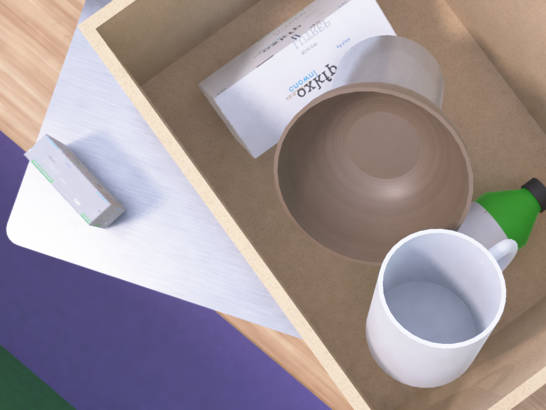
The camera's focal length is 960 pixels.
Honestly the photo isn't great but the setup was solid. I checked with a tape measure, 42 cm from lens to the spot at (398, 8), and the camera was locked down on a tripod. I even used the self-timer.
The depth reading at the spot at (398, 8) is 42 cm.
